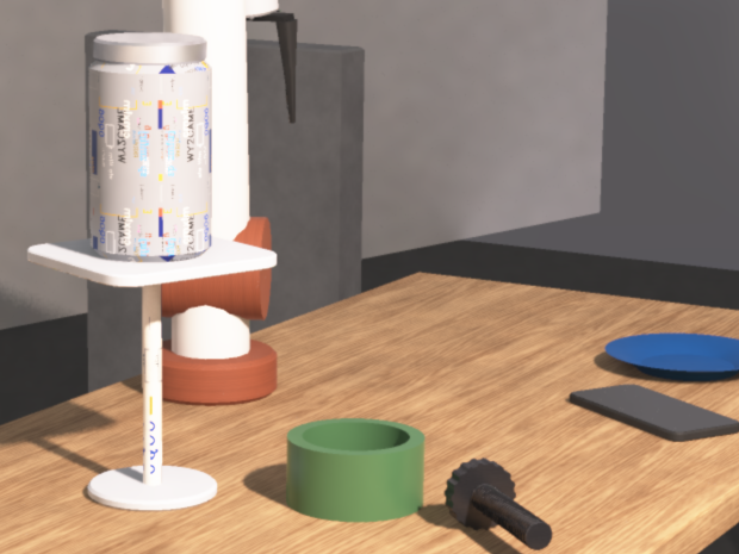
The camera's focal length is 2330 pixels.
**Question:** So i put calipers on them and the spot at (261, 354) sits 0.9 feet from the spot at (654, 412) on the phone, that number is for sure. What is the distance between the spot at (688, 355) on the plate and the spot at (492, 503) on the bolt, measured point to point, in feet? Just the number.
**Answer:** 1.6

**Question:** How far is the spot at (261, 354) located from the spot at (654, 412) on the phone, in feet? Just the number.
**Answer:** 0.9

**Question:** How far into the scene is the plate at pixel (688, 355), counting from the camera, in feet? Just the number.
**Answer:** 5.7

